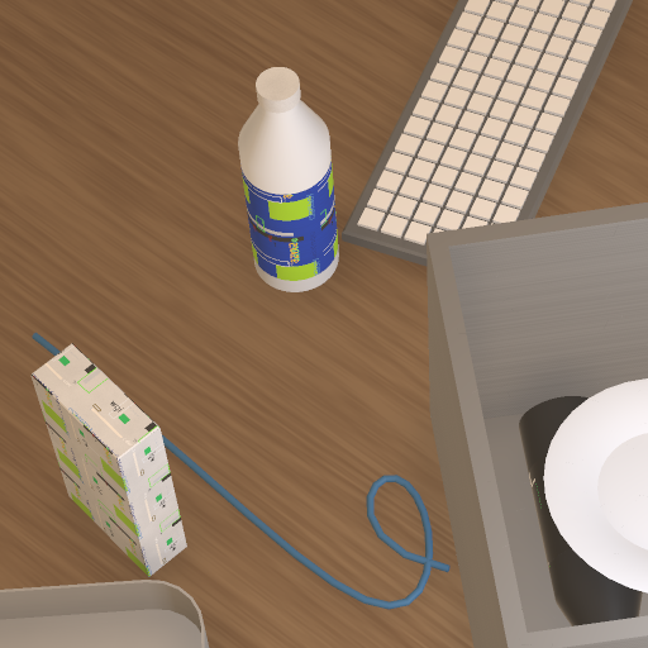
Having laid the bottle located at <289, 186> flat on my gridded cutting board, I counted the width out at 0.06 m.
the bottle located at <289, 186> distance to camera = 1.44 m
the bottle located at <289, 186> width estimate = 0.06 m
